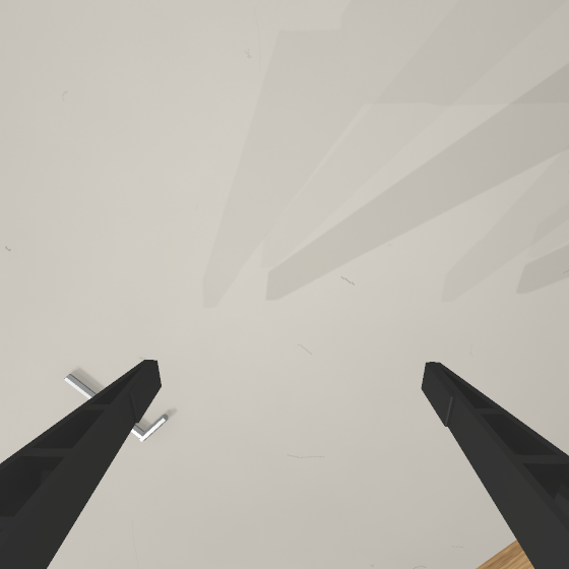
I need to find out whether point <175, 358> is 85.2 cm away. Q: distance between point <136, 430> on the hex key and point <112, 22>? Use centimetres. 15.2
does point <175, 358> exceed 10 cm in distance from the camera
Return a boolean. True
